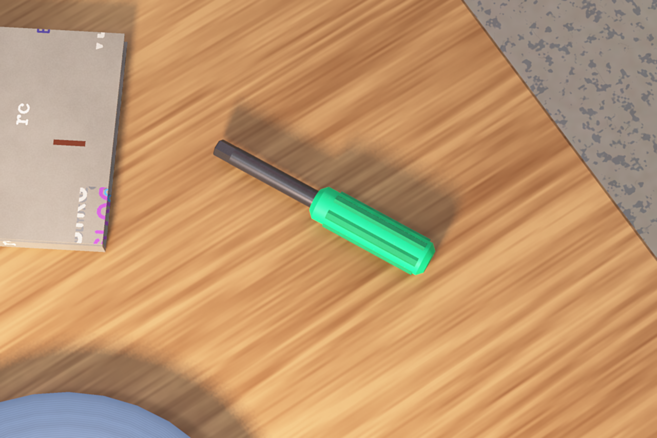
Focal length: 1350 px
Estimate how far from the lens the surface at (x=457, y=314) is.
The depth is 70 centimeters.
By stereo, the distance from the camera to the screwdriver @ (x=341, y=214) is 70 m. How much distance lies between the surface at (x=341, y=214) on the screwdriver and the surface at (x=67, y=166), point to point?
I'd say 14.6 centimeters.
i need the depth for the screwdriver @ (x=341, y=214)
About 69.5 centimeters, going by the photo. Is 70 m a typo?
